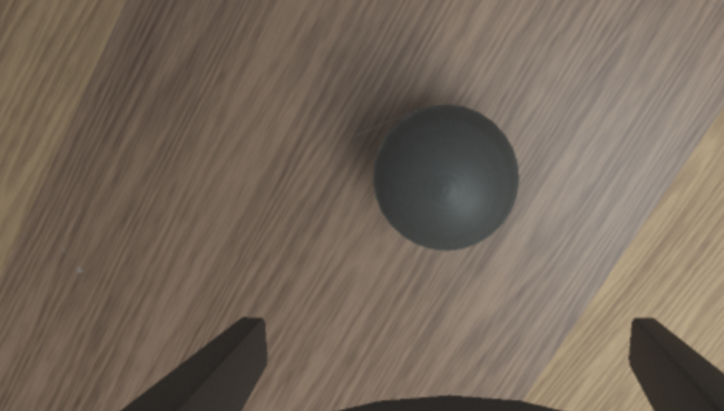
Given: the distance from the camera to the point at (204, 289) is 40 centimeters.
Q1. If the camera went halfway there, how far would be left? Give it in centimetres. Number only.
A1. 20

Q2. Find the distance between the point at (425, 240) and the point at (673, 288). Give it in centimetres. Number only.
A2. 16.8

